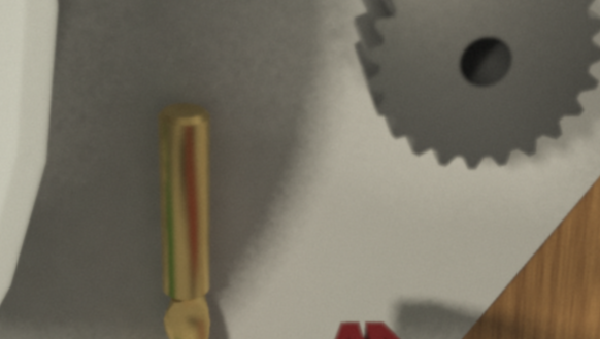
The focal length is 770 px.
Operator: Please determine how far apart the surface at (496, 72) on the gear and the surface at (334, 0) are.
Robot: 0.028m
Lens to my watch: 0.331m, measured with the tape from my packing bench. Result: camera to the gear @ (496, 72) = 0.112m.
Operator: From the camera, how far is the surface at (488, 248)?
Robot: 0.143m
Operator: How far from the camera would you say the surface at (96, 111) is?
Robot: 0.129m
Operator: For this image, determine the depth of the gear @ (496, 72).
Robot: 0.112m
